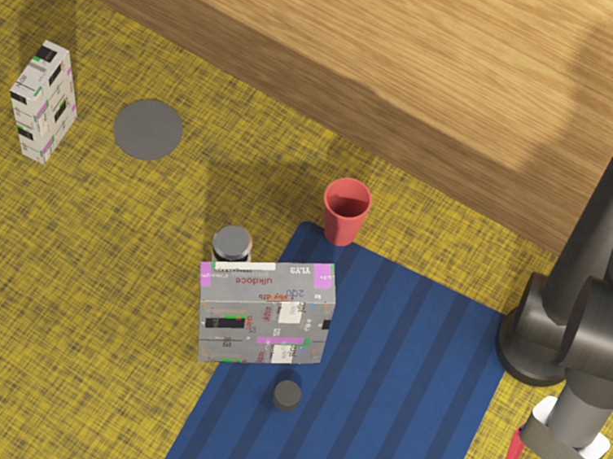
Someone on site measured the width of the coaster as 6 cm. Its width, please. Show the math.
True span = 6.0 cm, as given
No estimate is needed, so the answer is 6.0 cm.
